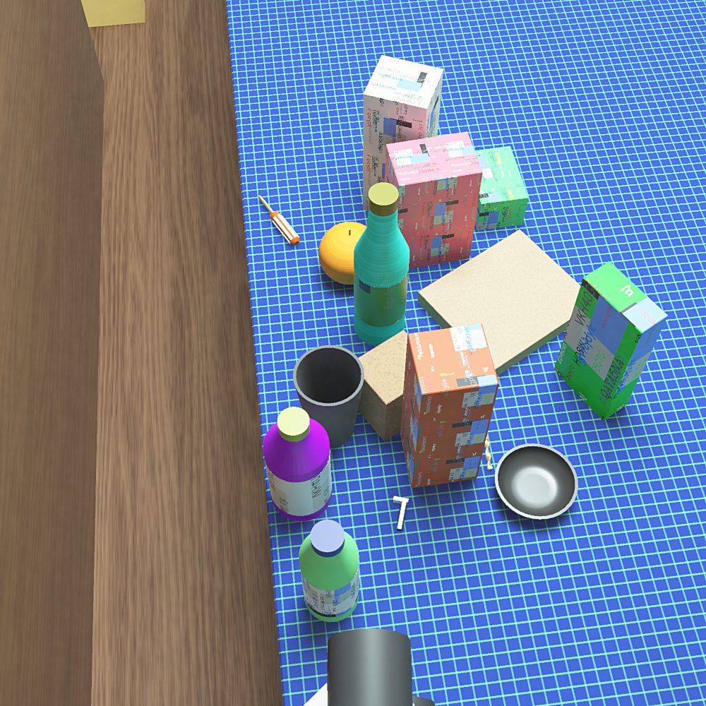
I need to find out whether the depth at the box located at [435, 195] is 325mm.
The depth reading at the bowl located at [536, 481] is 1049mm.
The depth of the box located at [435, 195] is 1104mm.
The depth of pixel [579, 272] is 1205mm.
